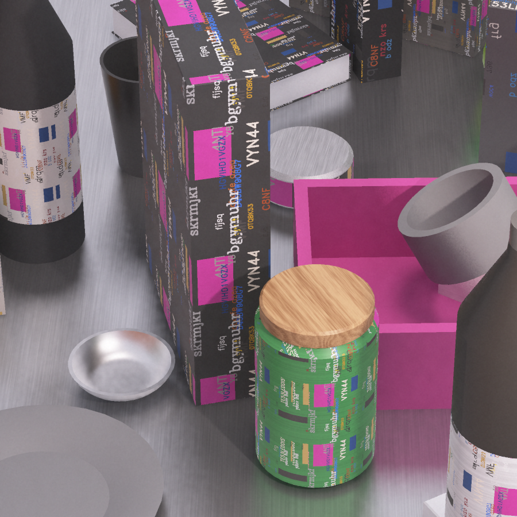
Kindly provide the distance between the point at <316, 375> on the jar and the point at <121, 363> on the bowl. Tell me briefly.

Close to 23 cm.

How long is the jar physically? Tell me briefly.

Around 16 cm long.

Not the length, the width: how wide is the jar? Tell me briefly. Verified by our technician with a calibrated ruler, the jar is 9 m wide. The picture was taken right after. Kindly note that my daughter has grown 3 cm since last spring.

9 m can't be right. It looks like about 9 cm.

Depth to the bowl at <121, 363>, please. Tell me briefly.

That's 171 cm.

